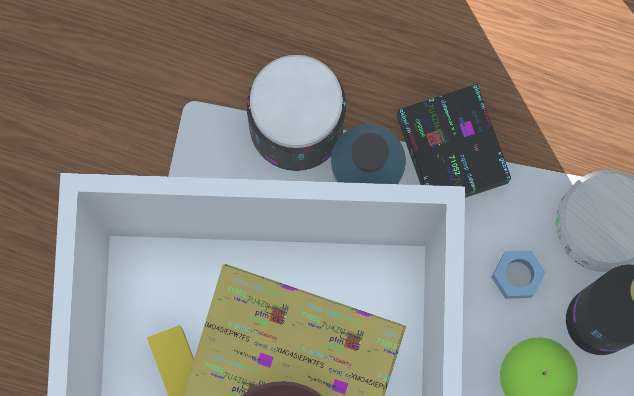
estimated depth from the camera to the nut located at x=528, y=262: 1.46m
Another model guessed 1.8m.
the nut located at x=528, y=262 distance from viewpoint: 1.46m
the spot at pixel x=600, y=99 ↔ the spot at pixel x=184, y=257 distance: 0.39m
